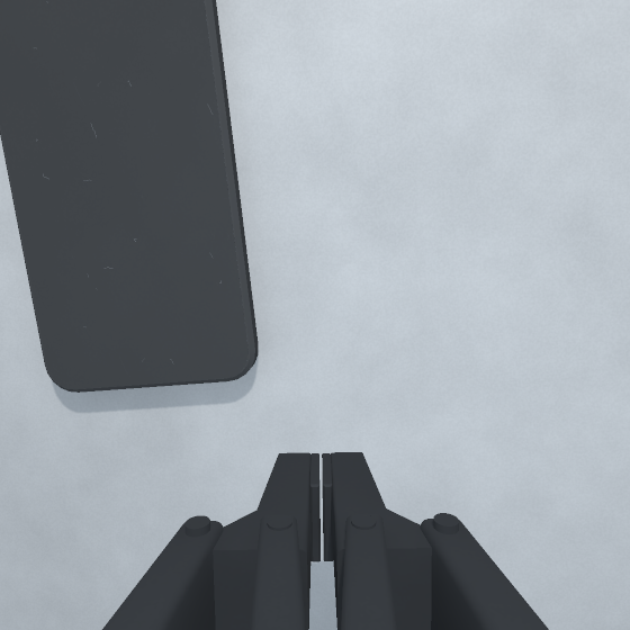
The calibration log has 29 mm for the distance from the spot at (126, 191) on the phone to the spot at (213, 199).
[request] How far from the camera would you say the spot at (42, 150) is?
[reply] 148 mm
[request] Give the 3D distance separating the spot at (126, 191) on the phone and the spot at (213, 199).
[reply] 29 mm
